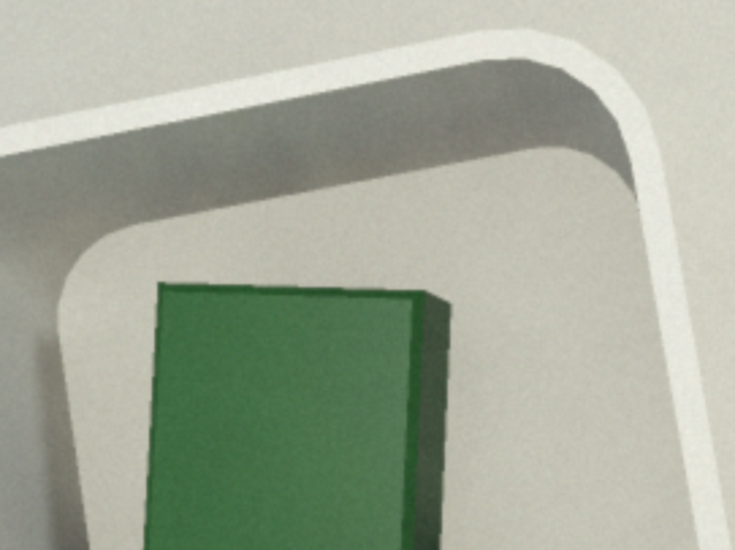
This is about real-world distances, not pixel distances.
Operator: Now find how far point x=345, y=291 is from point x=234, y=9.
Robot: roughly 6 cm
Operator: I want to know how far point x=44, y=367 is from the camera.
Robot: roughly 21 cm
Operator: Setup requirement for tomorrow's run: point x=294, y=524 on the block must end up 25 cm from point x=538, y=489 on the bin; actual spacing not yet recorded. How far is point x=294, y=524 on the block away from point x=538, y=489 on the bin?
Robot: roughly 4 cm
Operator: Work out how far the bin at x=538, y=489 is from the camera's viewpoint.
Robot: roughly 19 cm
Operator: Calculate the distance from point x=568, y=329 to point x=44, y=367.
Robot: roughly 8 cm
